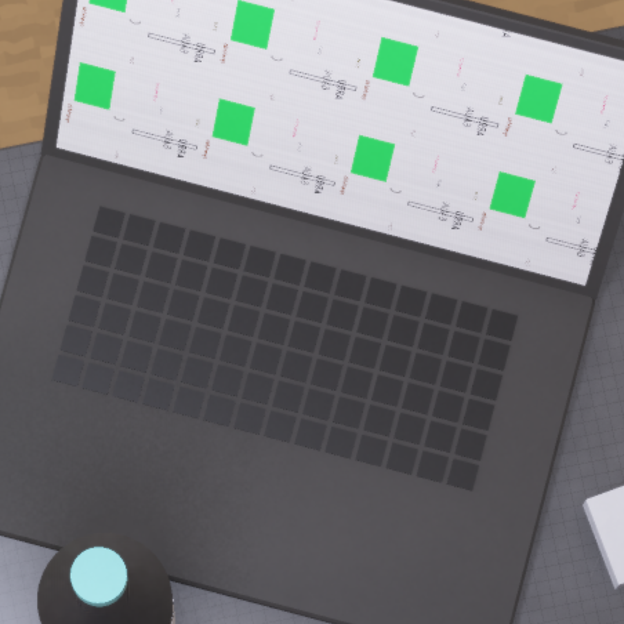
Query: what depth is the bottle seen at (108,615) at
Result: Approx. 2.36 m
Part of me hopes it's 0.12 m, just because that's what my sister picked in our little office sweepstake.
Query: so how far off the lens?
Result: Approx. 2.36 m
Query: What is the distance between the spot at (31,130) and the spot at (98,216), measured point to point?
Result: Approx. 0.97 m
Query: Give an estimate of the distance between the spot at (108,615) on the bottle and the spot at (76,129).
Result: Approx. 0.38 m
